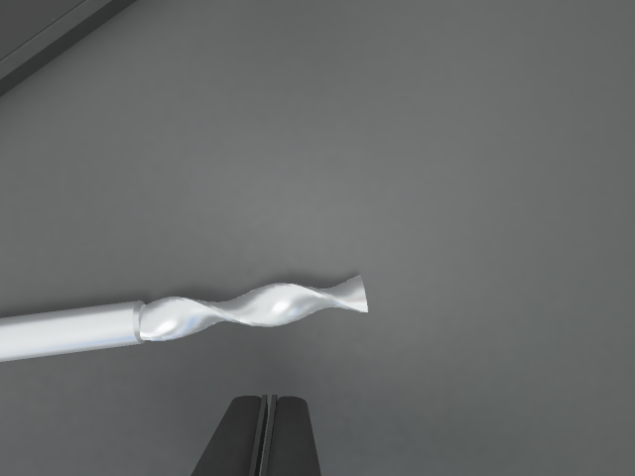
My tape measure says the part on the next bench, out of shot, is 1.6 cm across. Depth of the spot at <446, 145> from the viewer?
9.8 cm
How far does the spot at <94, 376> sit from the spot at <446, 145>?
10 cm
